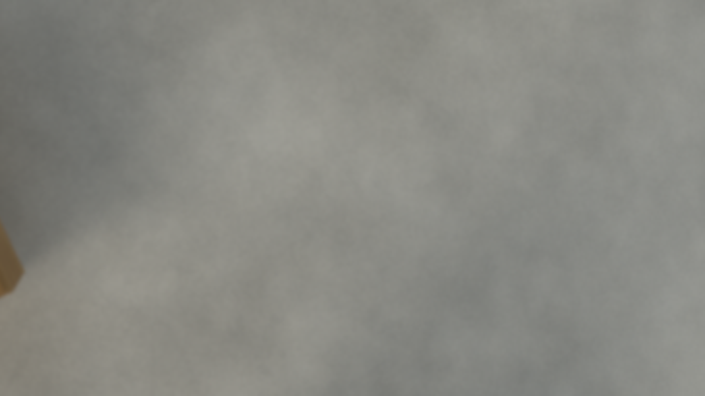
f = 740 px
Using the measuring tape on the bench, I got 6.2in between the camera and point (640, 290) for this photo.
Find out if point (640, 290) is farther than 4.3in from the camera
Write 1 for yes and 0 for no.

1

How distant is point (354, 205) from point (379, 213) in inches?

I get 0.2in.

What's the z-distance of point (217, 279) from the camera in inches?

4.9in from the camera.

